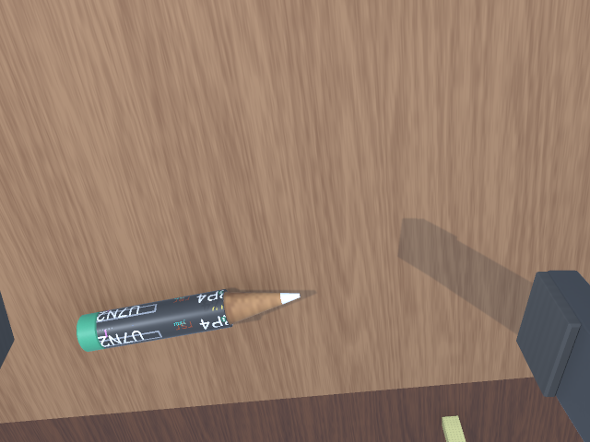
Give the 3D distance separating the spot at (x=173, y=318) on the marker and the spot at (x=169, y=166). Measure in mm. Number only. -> 75
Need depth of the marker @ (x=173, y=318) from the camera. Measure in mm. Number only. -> 290
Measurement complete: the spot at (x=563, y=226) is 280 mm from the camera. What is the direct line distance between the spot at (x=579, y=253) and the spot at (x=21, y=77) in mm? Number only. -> 253
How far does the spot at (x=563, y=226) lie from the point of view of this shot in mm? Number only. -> 280
